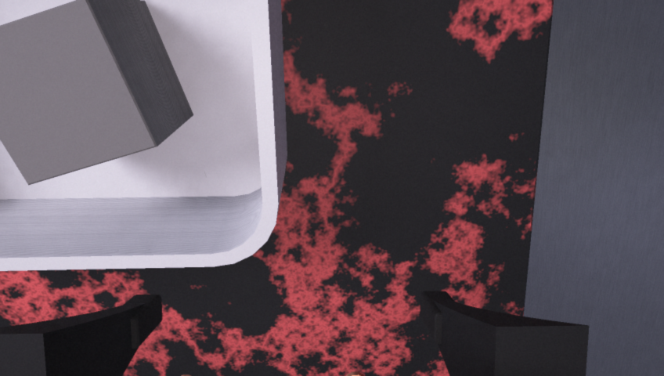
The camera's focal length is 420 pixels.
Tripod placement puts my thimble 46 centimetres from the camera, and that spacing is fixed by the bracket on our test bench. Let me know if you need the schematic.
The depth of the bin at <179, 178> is 24.4 centimetres.
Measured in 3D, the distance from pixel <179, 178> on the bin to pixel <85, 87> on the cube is 8.6 centimetres.
